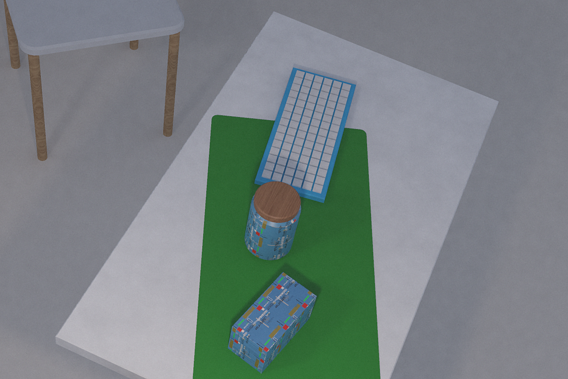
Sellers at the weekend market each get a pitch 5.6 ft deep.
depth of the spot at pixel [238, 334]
Its depth is about 4.8 ft.
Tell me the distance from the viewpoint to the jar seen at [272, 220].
Estimated at 5.1 ft.
